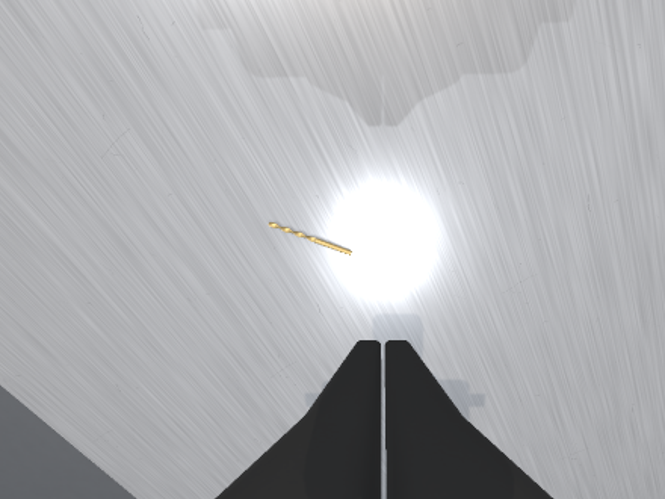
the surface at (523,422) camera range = 250 mm
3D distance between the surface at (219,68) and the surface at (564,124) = 179 mm
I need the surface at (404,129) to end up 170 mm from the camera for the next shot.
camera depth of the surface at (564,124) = 166 mm
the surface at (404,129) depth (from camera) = 179 mm
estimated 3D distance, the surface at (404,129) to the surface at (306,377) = 187 mm
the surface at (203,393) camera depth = 278 mm
